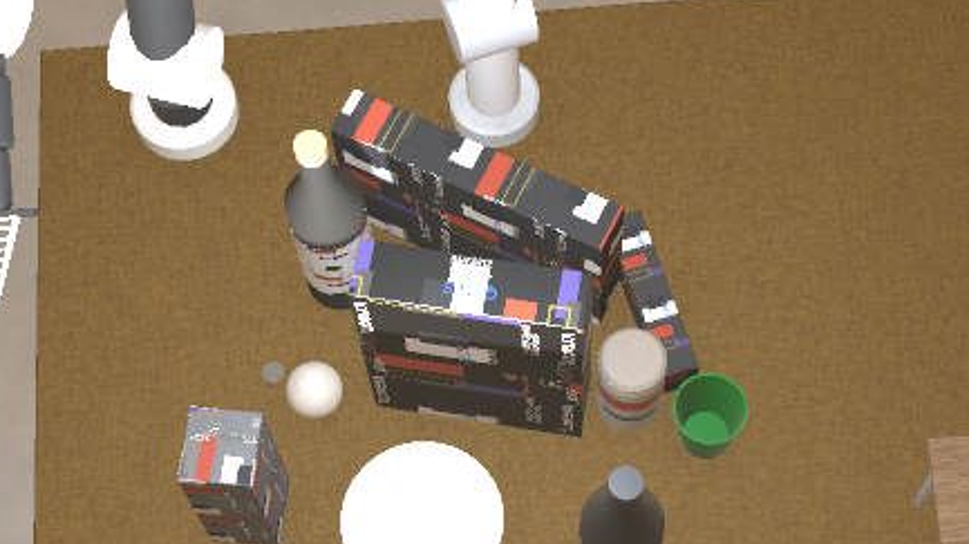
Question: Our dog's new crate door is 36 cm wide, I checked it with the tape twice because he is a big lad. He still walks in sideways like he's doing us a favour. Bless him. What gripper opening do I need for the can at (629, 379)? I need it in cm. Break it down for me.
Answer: Distance ≈ 194.1 cm
Opposite edges: (598, 379), (663, 379)
Size in pixels = 663 − 598 = 65 px
Focal length ≈ 2030 px
Actual size = distance × size in pixels ÷ focal length = 194.1 × 65 ÷ 2030 = 6.2 cm
